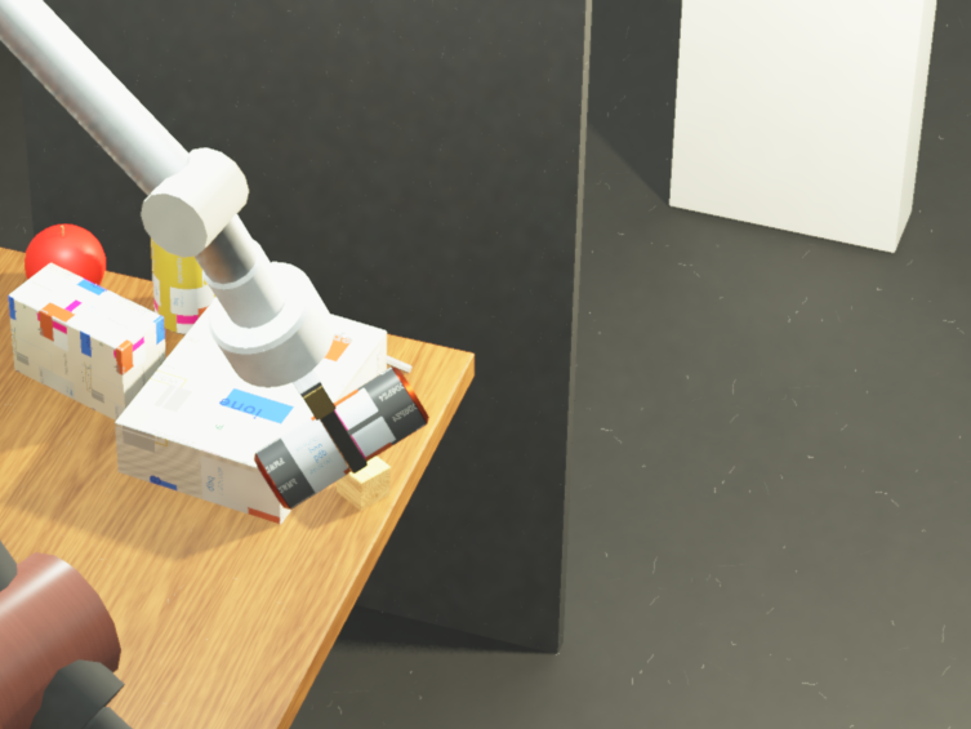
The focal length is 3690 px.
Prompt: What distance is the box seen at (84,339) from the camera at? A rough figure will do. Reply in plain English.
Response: The camera is separated from the box seen at (84,339) by 3.3 m.

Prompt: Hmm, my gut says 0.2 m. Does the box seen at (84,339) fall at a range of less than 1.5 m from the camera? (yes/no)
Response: no

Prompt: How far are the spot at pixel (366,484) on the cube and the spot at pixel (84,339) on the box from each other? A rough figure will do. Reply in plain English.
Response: The spot at pixel (366,484) on the cube and the spot at pixel (84,339) on the box are 0.3 m apart.

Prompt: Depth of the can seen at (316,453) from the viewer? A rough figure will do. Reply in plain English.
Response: The depth of the can seen at (316,453) is 2.8 m.

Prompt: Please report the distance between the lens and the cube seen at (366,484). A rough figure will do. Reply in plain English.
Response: Relative to the camera, the cube seen at (366,484) sits at a depth of 3.2 m.

